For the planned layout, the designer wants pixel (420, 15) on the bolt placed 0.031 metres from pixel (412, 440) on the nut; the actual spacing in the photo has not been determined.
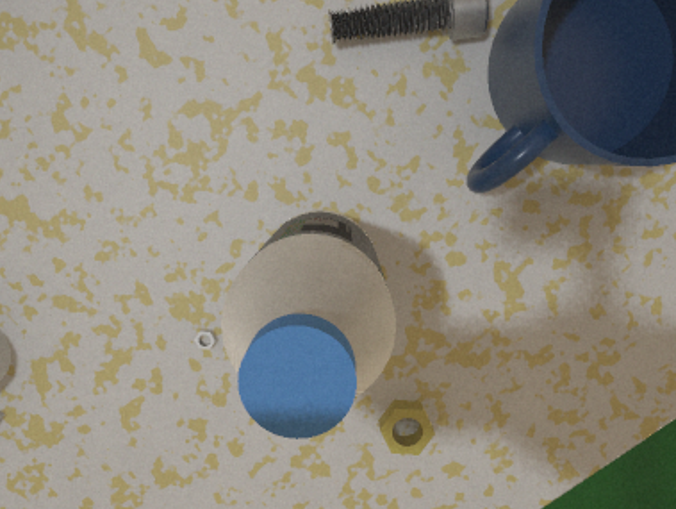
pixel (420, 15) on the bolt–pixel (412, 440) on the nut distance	0.213 metres
